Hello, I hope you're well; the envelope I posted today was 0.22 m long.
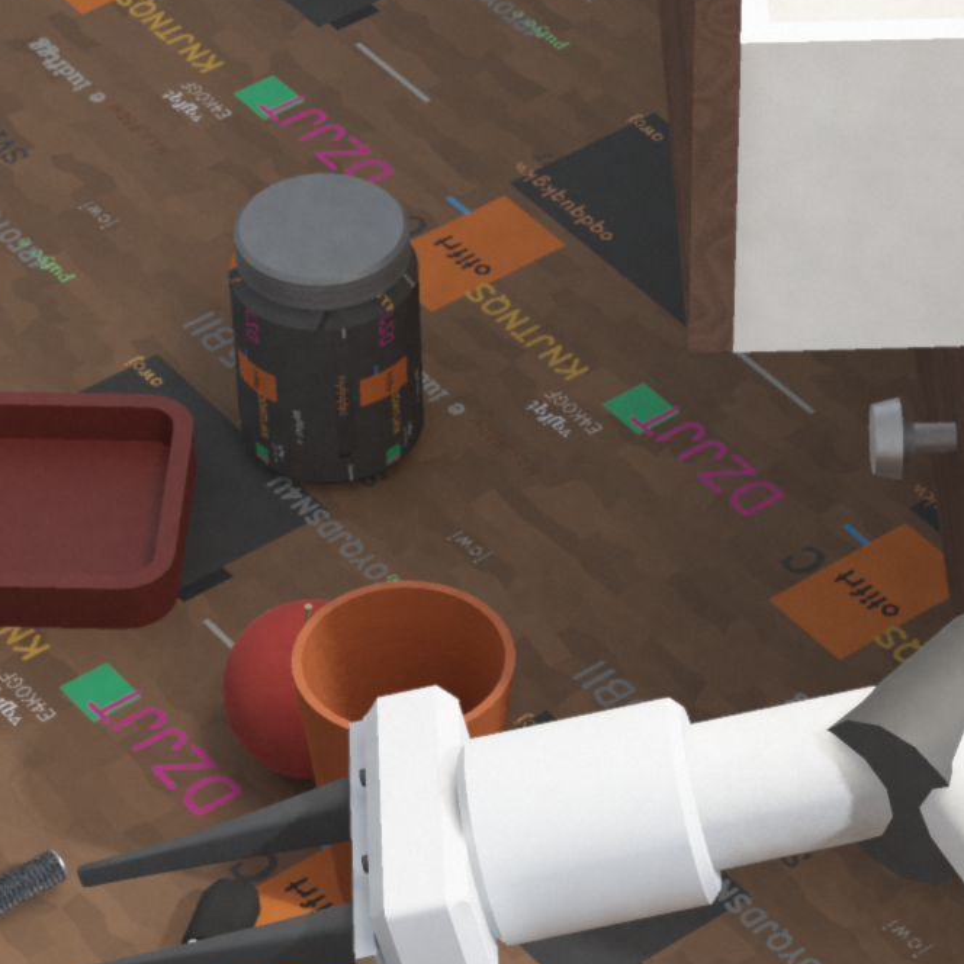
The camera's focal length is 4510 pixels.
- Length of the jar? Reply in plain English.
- Roughly 0.11 m at its longest.
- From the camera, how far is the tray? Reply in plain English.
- I'd estimate 1.6 m.
